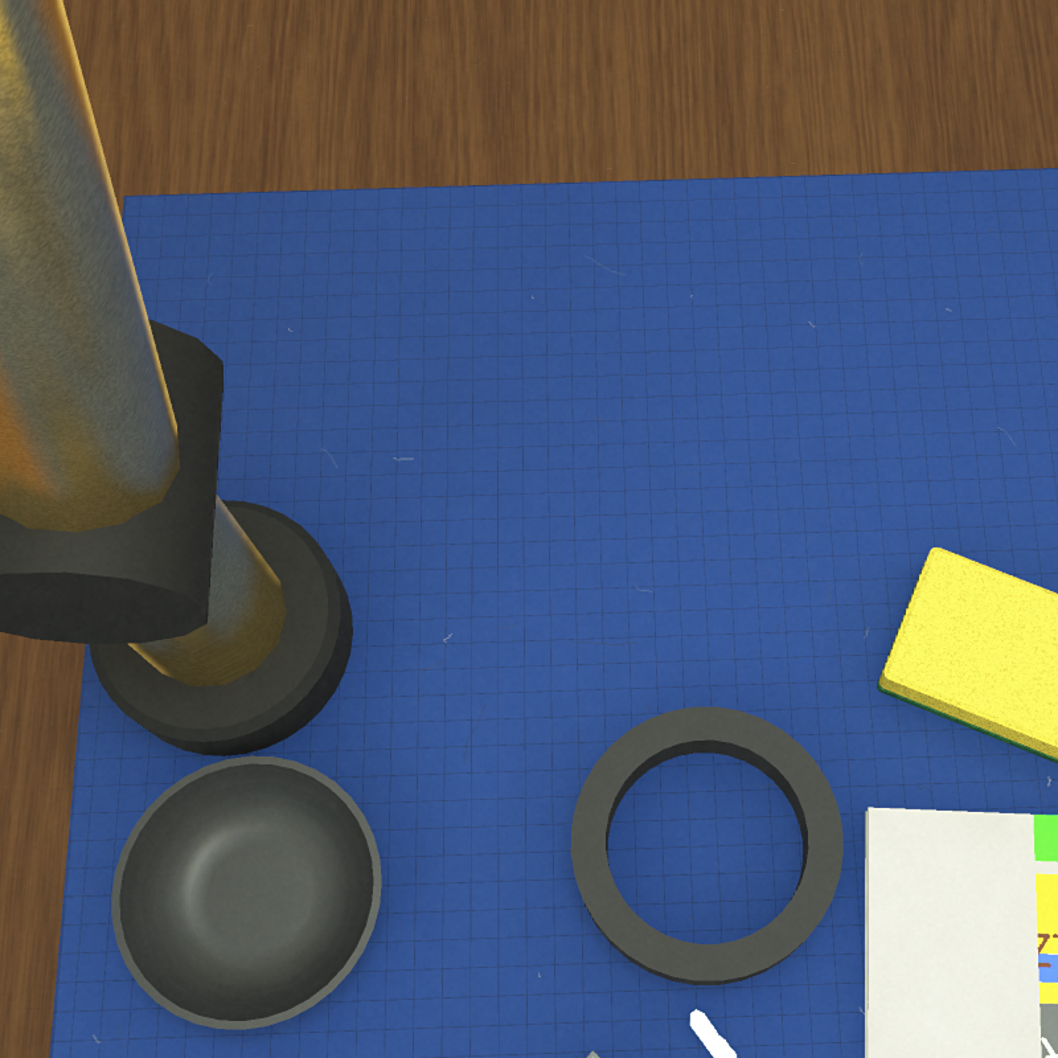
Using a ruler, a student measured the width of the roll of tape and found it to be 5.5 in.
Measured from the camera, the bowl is 33.5 in away.
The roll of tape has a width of 5.5 in.
